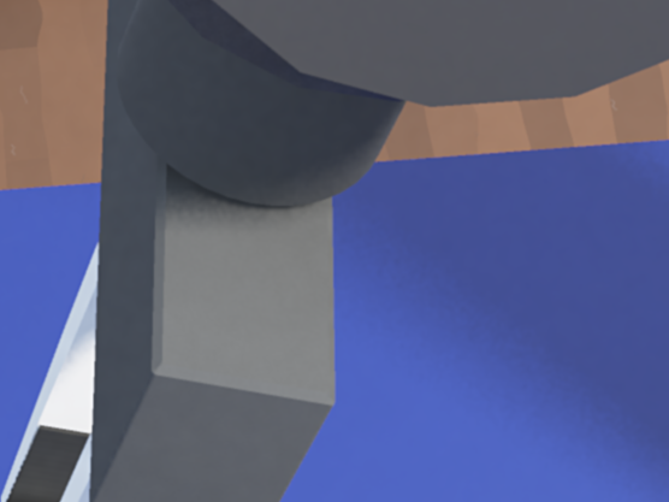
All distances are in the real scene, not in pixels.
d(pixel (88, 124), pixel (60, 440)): 1120 mm.
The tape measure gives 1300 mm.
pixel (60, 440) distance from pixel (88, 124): 1300 mm.
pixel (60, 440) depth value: 863 mm.
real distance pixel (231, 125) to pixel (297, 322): 42 mm.
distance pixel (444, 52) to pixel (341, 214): 532 mm.
